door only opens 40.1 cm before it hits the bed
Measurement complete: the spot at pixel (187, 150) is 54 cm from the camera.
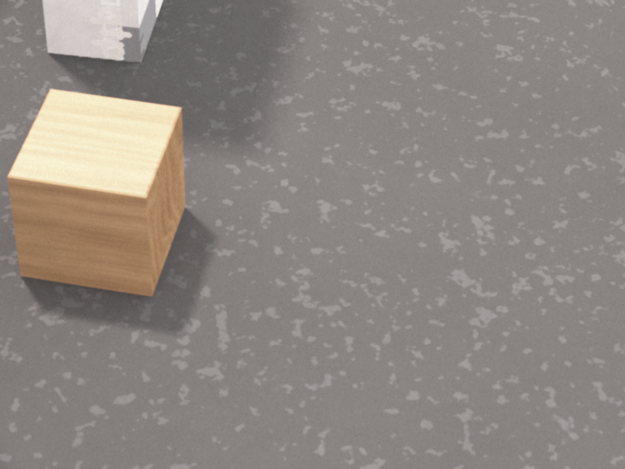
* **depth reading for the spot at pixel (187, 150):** 54 cm
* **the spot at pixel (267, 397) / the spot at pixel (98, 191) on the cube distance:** 7.3 cm
